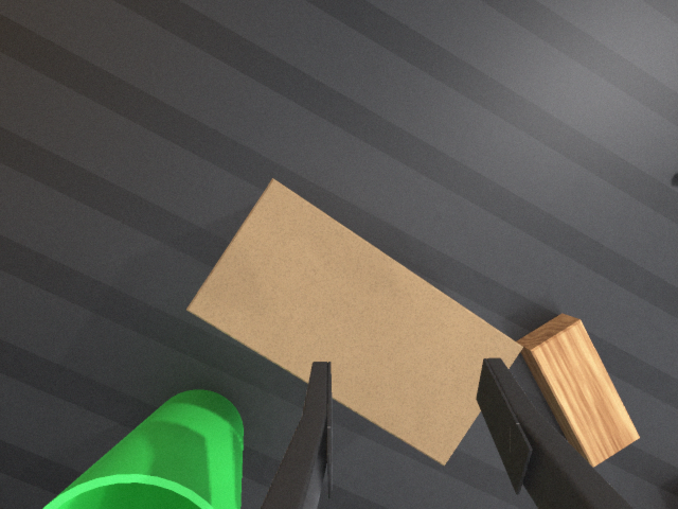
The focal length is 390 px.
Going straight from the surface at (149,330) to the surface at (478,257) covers 7.7 inches.
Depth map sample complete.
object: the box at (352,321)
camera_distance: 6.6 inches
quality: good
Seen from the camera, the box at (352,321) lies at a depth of 6.6 inches.
